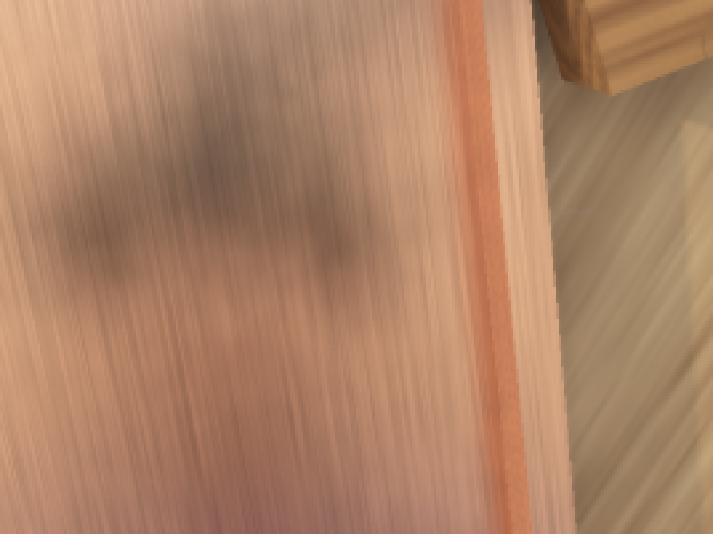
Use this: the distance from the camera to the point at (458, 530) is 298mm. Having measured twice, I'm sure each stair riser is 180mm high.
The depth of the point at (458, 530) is 298mm.
